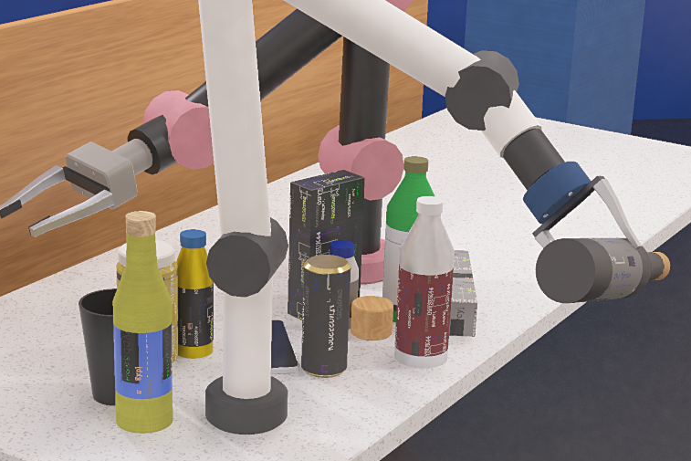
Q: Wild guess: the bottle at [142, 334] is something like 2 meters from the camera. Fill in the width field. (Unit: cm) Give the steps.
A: Distance from the camera: about 150.8 cm
Opposite edges: (113, 322), (170, 321)
Apparent span = sqrt((170 - 113)^2 + (322 - 321)^2) = 57 px
Focal length: about 1470 px
Actual span = distance from the camera * apparent span / focal length = 150.8 * 57 / 1470 = 5.8 cm
